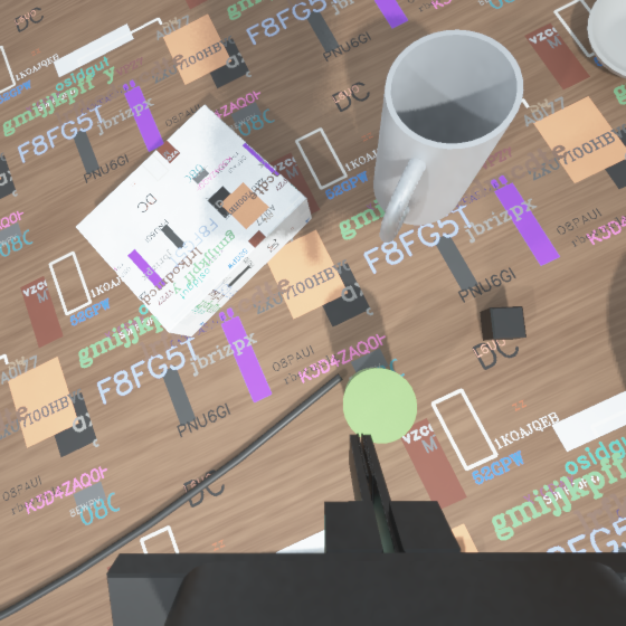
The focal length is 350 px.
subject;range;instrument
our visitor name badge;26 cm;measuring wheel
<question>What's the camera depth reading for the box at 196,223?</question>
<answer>~25.2 cm</answer>
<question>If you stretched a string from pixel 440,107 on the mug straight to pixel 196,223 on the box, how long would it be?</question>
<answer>~18.7 cm</answer>
